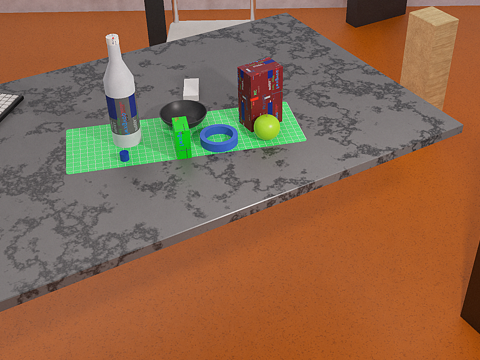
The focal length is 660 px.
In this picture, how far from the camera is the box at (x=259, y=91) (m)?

1.73 metres.

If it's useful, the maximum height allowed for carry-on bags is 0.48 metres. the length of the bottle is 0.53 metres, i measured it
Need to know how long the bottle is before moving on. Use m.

0.53 metres.

